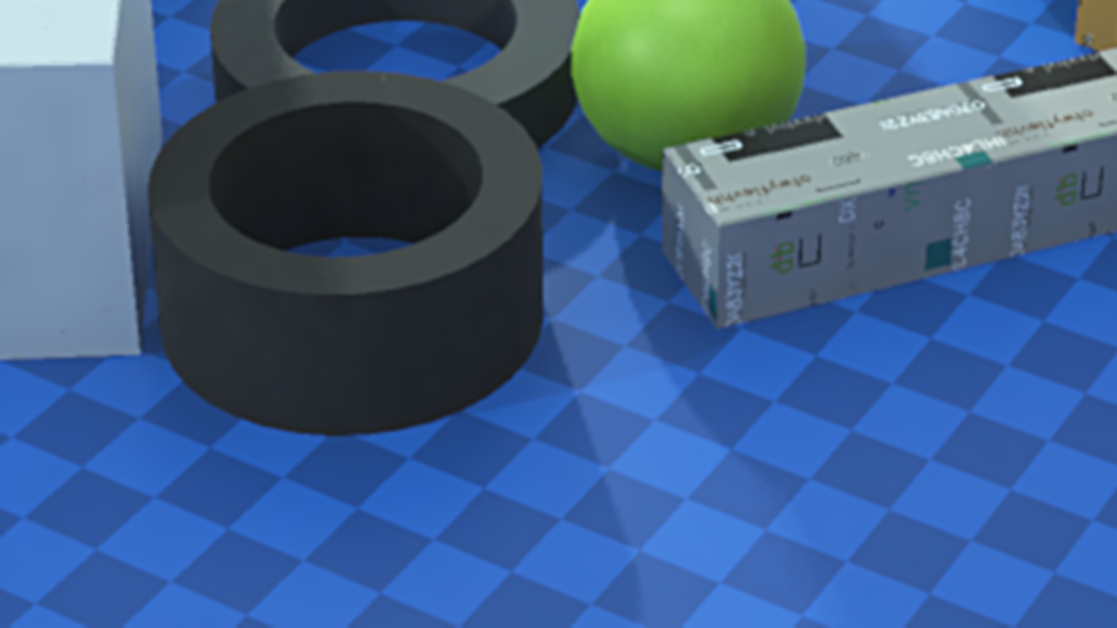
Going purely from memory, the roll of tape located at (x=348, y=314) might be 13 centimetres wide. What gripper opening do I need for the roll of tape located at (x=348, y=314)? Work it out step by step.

Depth ≈ 90.1 cm
Edge pixels: (155, 253), (542, 253)
Span in the image = 542 - 155 = 387 px
Focal length ≈ 3280 px
True span = depth * span in the image / focal length = 90.1 * 387 / 3280 = 10.6 cm
